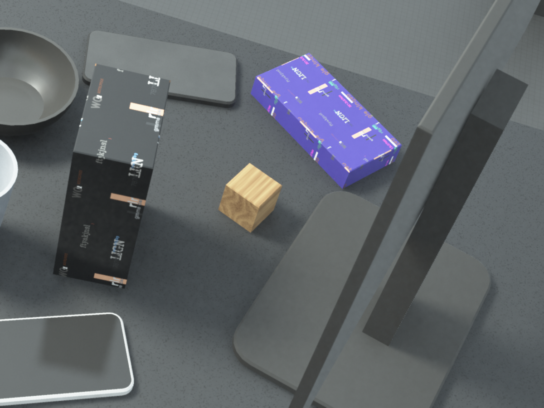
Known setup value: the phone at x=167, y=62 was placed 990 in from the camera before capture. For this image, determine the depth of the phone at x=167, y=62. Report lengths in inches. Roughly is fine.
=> Roughly 49 in. The 990 in figure must have the wrong number or unit.
